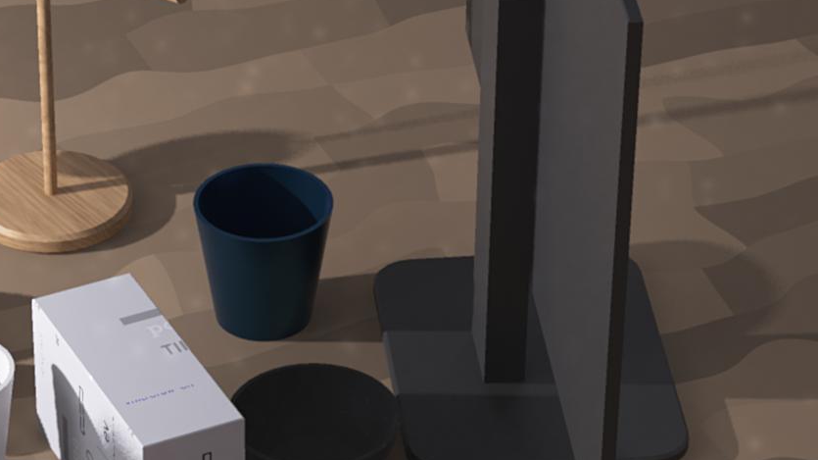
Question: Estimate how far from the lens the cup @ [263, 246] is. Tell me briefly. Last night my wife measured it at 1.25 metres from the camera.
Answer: 1.25 metres, going by the figure you gave.

